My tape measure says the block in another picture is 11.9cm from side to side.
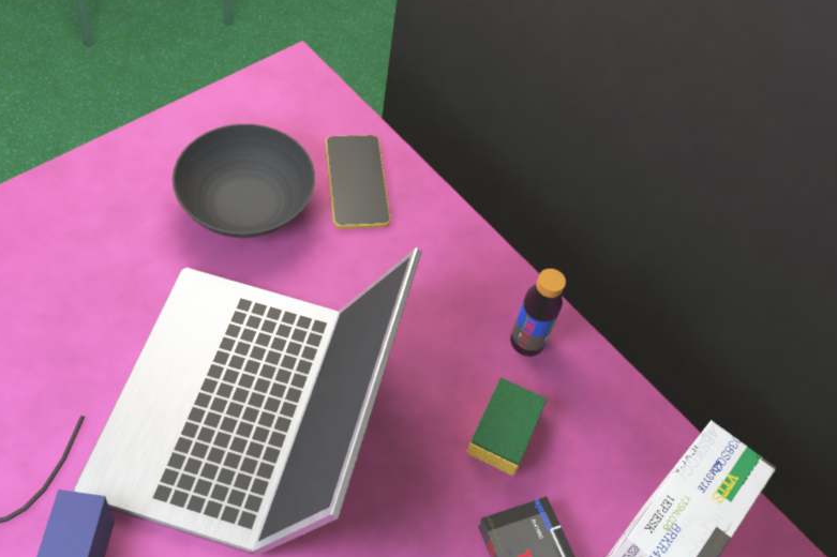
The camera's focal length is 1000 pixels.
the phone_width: 7.4cm
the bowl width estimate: 18.1cm
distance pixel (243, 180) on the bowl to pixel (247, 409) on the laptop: 33.9cm
